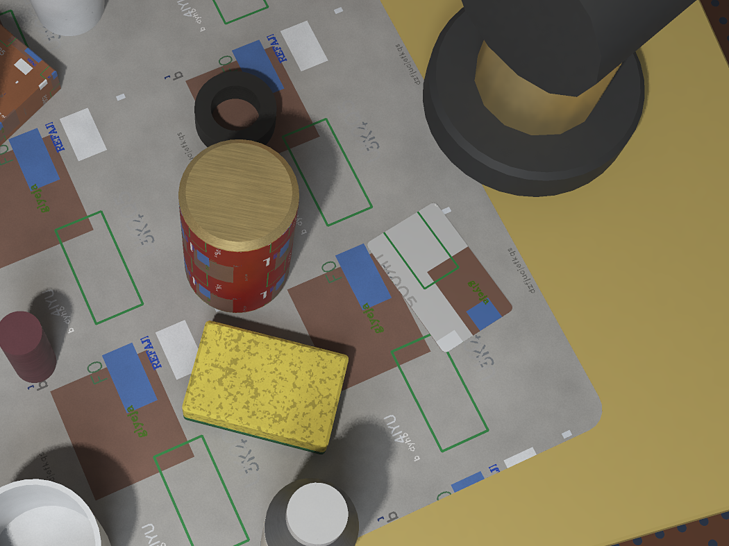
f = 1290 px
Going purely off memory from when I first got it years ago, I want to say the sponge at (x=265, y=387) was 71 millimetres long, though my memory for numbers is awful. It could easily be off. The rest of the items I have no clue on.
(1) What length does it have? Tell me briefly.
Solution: Looks like 88 millimetres.
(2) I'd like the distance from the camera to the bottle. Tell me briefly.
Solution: I'd estimate 632 millimetres.
